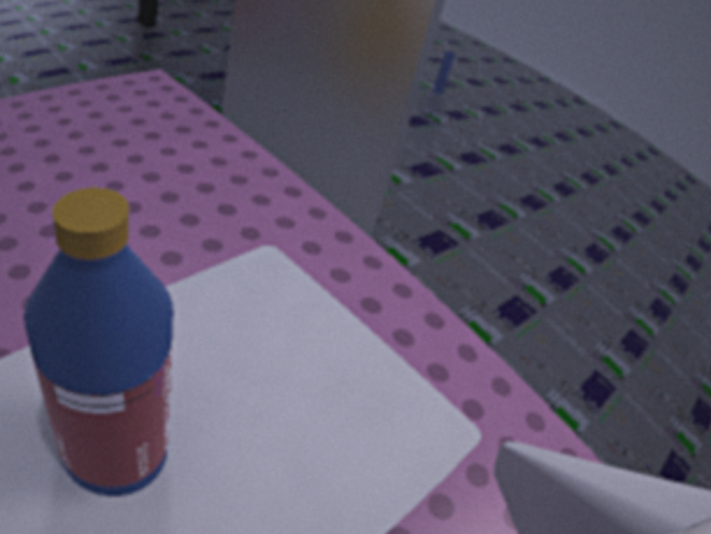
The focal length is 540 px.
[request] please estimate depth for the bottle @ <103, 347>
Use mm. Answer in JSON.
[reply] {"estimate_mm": 195}
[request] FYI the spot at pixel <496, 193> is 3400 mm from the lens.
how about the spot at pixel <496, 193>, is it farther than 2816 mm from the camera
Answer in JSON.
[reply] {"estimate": true}
